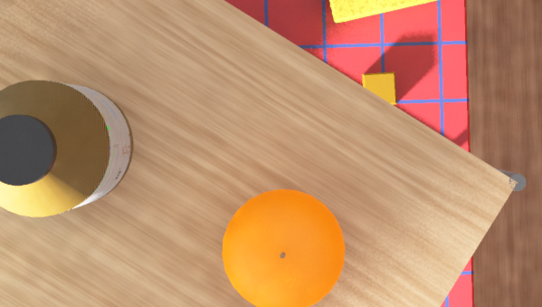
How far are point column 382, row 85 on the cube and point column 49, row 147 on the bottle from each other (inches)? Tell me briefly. Straight line: 30.9 in.
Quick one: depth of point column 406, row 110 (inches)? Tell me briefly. Close to 61.8 in.
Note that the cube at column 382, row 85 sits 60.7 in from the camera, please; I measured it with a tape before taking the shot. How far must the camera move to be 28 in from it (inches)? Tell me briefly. Going by the figure you gave, it's 32.7 in.
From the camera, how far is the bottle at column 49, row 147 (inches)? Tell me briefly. 30.8 in from the camera.
